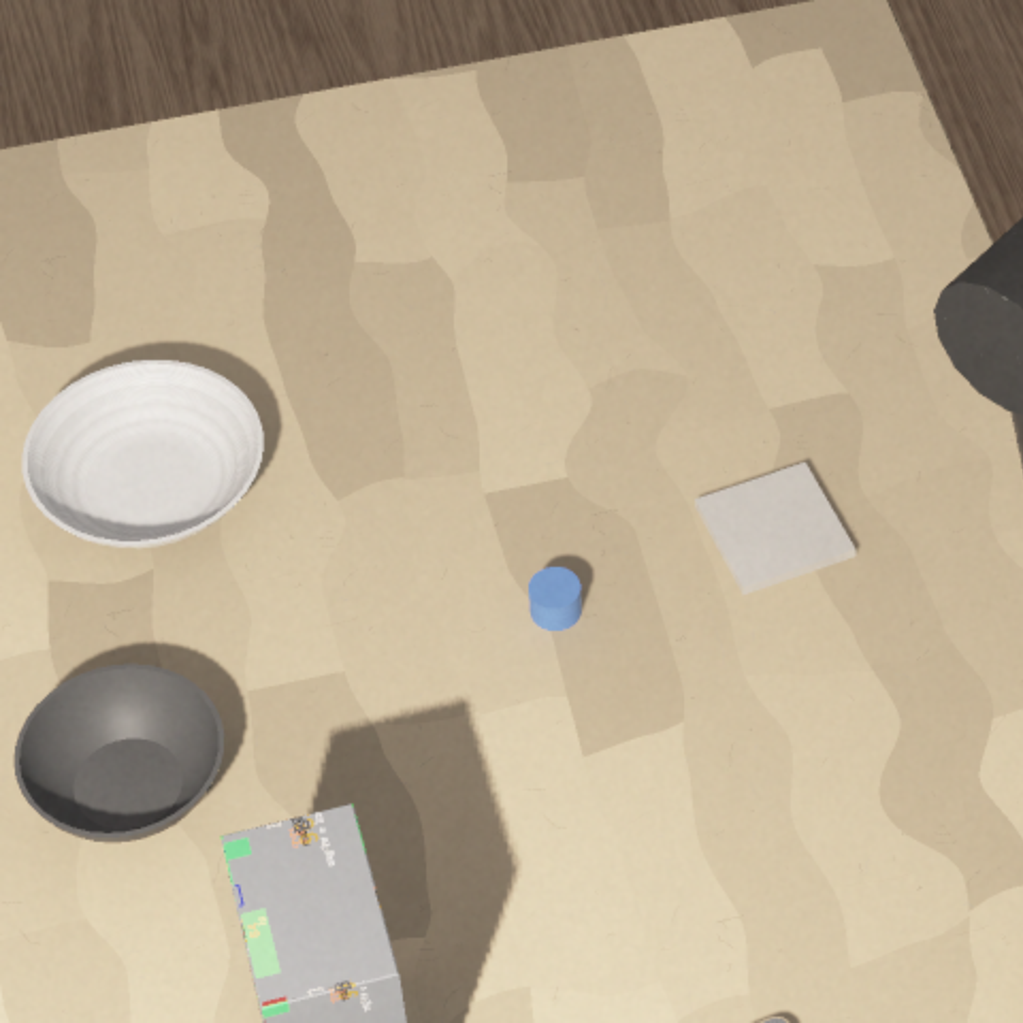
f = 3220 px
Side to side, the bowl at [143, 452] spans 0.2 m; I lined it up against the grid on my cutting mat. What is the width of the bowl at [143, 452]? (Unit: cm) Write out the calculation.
Physical span ≈ 20.0 cm, as given
No estimate is needed, so the answer is 20.0 cm.
